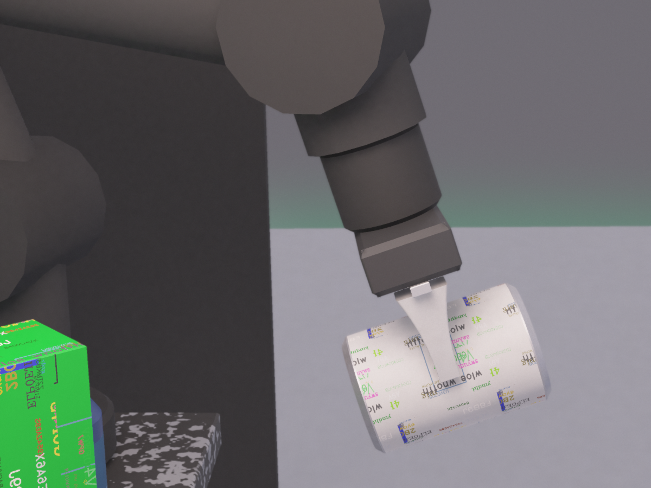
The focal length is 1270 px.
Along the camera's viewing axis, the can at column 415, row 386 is 73 cm out.
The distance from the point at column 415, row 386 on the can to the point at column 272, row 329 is 53.1 cm.
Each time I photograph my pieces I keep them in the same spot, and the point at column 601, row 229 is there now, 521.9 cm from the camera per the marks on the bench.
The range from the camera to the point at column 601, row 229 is 521.9 cm.
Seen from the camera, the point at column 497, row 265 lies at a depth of 473.9 cm.
